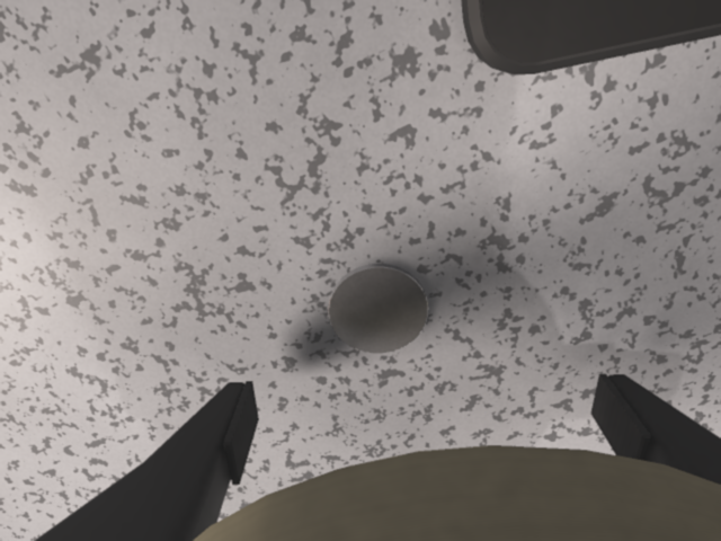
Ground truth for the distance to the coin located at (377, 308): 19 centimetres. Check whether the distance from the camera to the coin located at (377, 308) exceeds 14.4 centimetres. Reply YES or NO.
YES.
